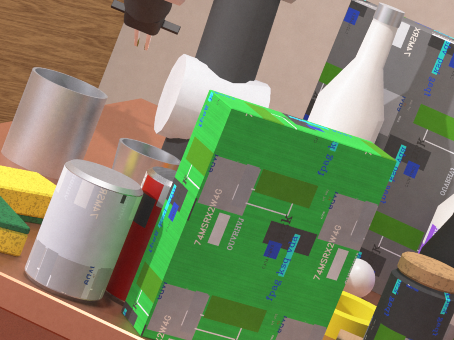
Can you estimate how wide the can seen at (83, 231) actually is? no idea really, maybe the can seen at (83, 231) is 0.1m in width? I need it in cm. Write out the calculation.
Distance ≈ 197.3 cm
Opposite edges: (44, 216), (122, 246)
Span in the image = sqrt((122 - 44)^2 + (246 - 216)^2) = 84 px
Focal length ≈ 2240 px
True span = distance * span in the image / focal length = 197.3 * 84 / 2240 = 7.4 cm
